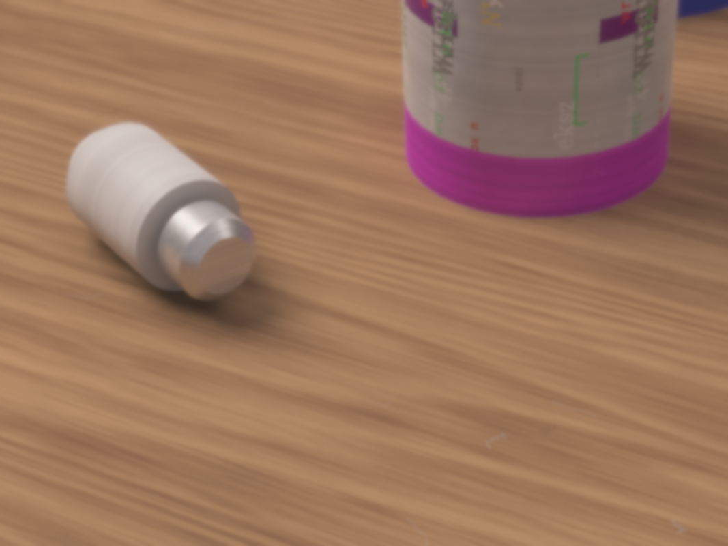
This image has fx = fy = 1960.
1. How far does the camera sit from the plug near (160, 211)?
0.39 m
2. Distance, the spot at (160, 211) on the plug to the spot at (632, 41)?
0.104 m
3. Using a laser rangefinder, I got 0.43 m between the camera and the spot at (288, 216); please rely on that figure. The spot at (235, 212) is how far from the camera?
0.405 m
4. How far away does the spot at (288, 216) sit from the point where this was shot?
0.43 m
